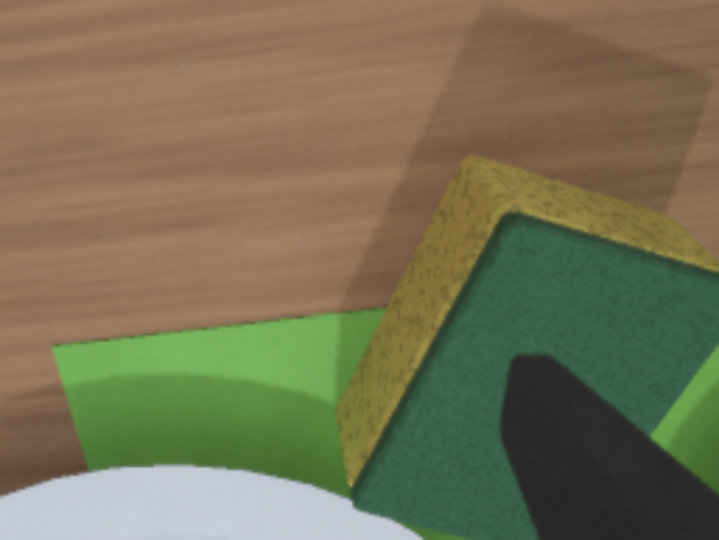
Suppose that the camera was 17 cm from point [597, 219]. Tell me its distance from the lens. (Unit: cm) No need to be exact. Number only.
17
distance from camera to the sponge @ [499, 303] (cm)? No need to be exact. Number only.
16
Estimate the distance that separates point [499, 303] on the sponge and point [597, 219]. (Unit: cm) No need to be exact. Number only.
3
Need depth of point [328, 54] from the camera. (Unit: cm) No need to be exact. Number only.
16
